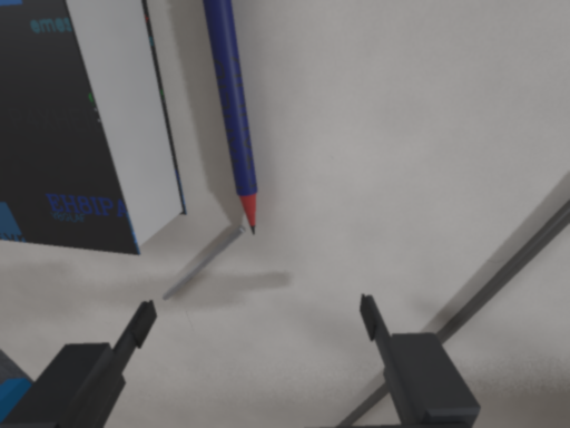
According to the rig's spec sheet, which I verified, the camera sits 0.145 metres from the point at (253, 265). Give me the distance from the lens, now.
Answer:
0.145 metres
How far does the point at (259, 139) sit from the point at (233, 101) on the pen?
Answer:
0.019 metres
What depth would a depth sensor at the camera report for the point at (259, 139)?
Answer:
0.114 metres
